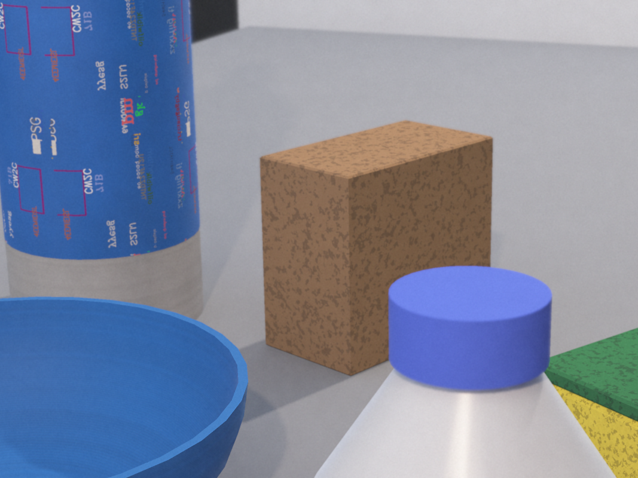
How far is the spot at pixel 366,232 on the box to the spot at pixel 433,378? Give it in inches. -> It's about 12 in.
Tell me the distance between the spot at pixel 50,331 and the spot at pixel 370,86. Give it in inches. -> About 26.6 in, straight-line.
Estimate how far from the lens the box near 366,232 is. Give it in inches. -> Approximately 21.5 in.
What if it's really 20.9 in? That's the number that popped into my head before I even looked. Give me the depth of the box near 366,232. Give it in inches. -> The box near 366,232 sits about 21.5 in away.
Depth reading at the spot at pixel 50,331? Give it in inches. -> Around 19.5 in.
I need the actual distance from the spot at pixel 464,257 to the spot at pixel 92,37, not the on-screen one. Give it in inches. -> Roughly 7.3 in in a straight line.
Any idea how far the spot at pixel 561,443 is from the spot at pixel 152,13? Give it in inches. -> That's roughly 14.2 in.
